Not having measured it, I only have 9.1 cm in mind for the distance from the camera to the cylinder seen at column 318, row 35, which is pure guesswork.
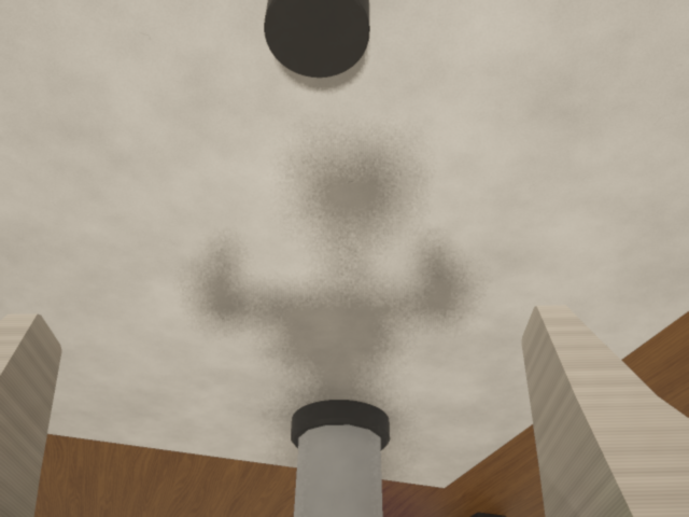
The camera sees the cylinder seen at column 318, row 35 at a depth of 23.5 cm.
